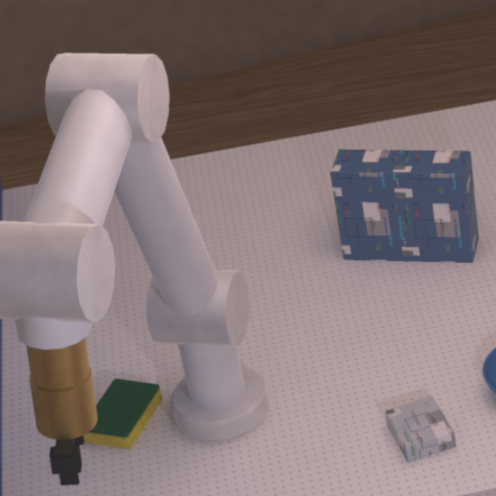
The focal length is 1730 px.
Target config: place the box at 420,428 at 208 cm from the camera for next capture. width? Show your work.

Depth ≈ 228.8 cm
Endpoints: (394, 437), (446, 420)
Size in the image = √((446 − 394)² + (437 − 420)²) = 55 px
Physical size = depth × size in the image ÷ focal length = 228.8 × 55 ÷ 1730 = 7.3 cm
